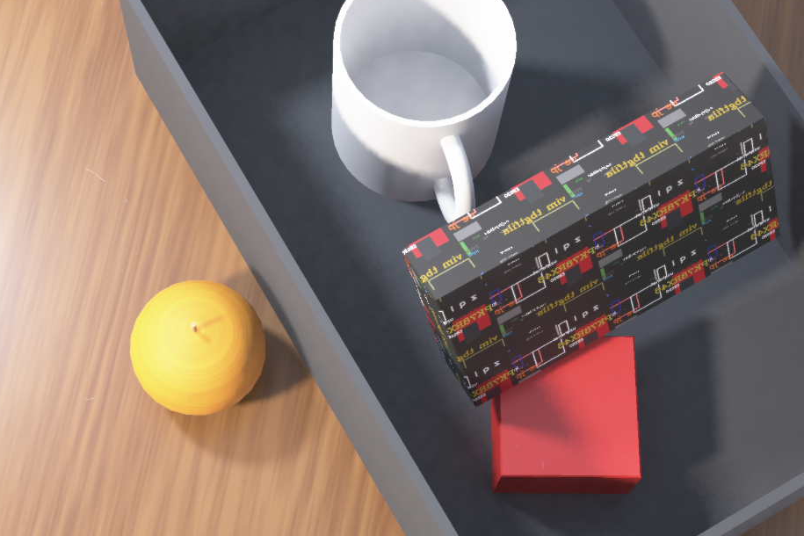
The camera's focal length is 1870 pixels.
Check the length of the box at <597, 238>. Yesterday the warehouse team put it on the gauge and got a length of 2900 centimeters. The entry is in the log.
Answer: Roughly 18.2 centimeters. The 2900 centimeters figure must have the wrong number or unit.
